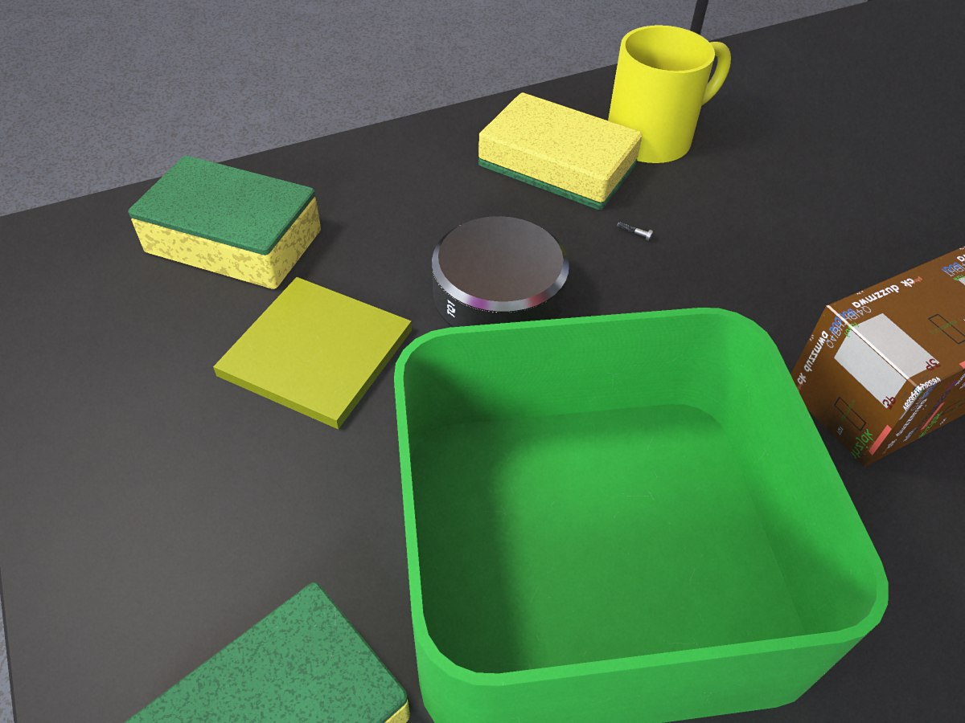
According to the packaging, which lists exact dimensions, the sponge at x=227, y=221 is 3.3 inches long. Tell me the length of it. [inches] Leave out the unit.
3.3
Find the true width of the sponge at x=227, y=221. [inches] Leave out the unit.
2.2
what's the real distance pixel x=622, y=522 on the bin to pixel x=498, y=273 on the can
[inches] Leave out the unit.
5
